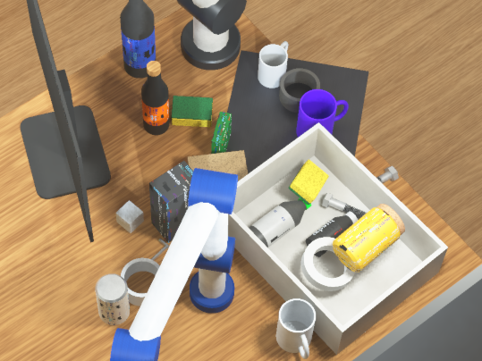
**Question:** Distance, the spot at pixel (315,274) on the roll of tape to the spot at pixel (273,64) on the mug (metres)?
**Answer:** 0.59

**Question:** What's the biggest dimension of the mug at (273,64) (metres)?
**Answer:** 0.1

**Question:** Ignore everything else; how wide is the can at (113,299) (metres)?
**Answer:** 0.06

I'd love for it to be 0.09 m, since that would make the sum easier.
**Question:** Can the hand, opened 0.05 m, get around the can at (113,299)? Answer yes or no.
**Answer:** no

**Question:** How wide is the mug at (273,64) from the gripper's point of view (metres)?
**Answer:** 0.06

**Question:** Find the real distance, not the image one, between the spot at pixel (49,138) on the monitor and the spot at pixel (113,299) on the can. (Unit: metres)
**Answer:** 0.5

